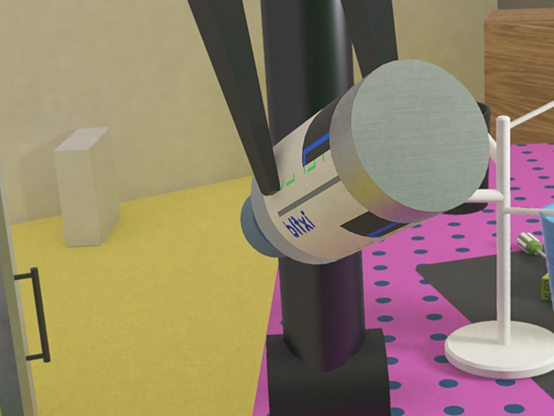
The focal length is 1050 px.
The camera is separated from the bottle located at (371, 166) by 31.6 centimeters.
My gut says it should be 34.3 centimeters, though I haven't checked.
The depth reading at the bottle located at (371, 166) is 31.6 centimeters.
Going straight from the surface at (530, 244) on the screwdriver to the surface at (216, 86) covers 348.8 centimeters.
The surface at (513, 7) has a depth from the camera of 530 centimeters.
